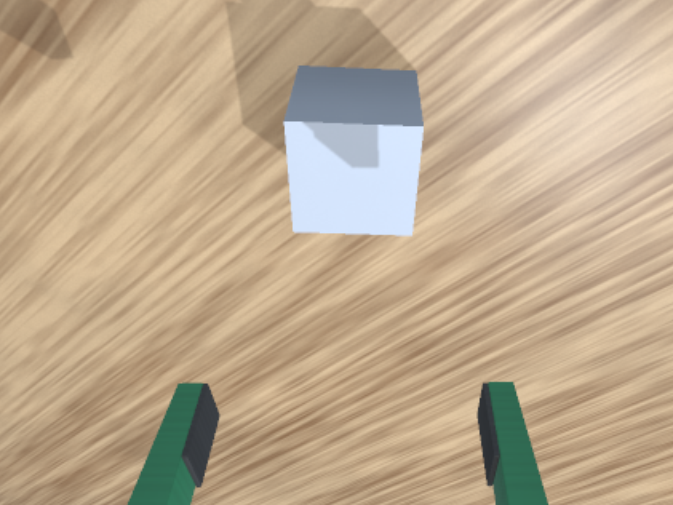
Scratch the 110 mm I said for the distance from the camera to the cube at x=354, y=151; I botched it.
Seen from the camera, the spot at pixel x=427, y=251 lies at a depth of 221 mm.
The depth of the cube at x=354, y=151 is 152 mm.
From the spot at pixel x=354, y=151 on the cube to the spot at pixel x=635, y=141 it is 105 mm.
